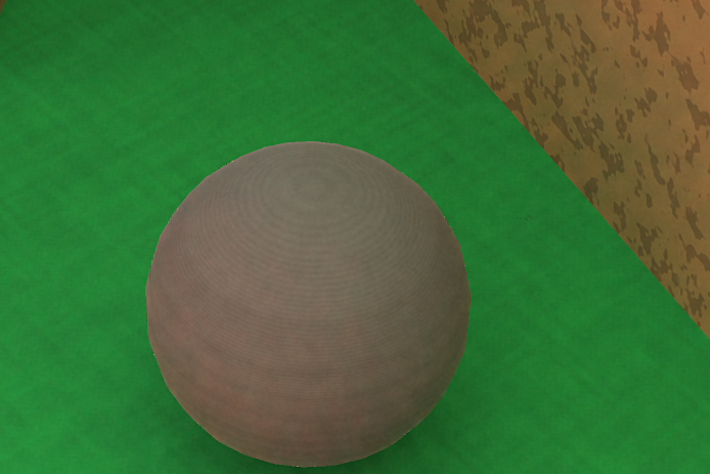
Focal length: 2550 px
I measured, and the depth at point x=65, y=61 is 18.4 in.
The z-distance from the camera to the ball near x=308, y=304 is 14.4 in.
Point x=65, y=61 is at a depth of 18.4 in.
